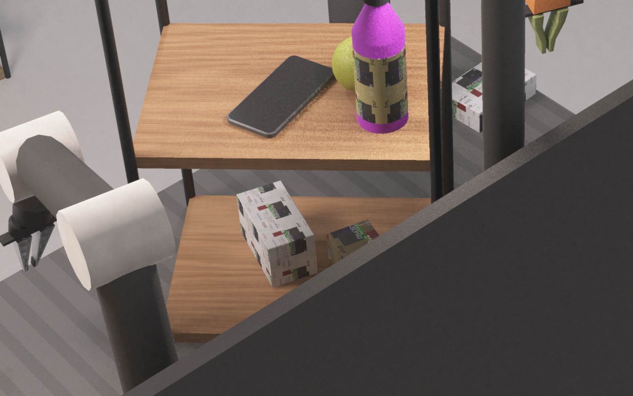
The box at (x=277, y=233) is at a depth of 2.3 meters.
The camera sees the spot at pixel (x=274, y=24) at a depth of 2.3 meters.
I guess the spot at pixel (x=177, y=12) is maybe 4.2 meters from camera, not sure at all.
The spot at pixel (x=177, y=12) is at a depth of 4.4 meters.
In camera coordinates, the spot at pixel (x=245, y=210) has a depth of 2.4 meters.
